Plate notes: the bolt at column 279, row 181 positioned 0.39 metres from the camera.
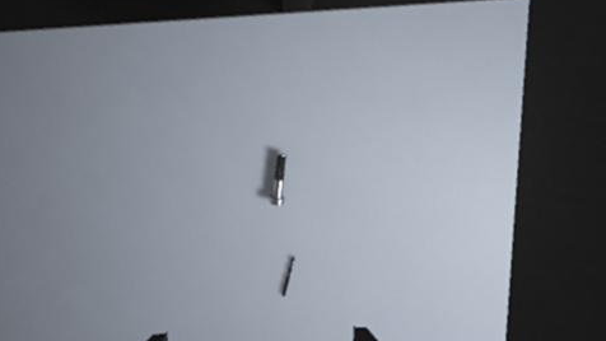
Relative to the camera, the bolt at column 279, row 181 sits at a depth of 0.39 metres.
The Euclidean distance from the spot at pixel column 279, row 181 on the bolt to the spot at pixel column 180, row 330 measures 0.26 metres.
